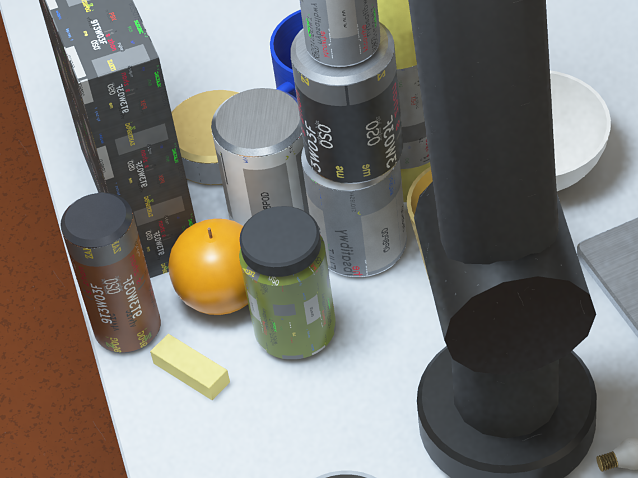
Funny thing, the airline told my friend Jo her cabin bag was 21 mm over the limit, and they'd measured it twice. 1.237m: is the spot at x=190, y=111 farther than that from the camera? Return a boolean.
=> True
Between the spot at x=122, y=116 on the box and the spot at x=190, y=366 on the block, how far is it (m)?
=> About 0.198m.
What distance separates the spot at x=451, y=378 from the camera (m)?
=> About 1.285m.
